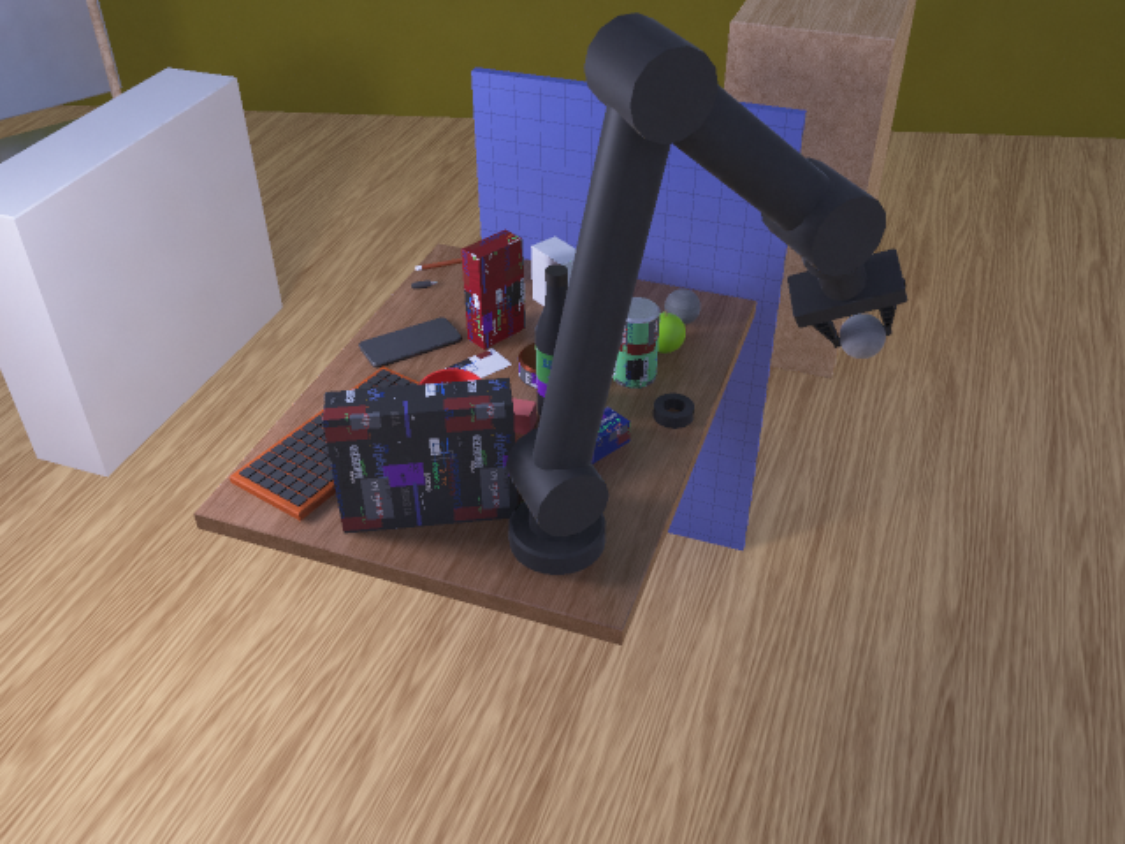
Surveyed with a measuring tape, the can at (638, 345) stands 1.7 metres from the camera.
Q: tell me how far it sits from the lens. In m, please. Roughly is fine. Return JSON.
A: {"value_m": 1.7}
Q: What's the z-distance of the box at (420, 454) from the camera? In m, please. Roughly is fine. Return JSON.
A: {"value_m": 1.4}
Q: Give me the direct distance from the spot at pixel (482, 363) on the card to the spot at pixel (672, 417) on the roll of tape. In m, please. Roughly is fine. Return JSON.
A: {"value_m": 0.4}
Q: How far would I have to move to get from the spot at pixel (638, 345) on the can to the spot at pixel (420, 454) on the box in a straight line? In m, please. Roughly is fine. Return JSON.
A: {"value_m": 0.4}
